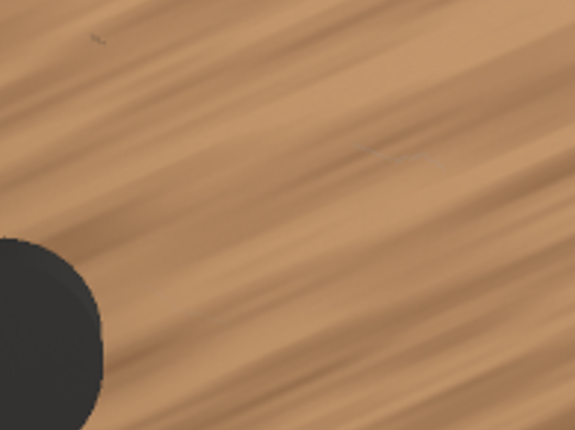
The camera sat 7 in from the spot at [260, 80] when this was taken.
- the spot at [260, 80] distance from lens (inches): 7
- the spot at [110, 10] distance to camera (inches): 6.8
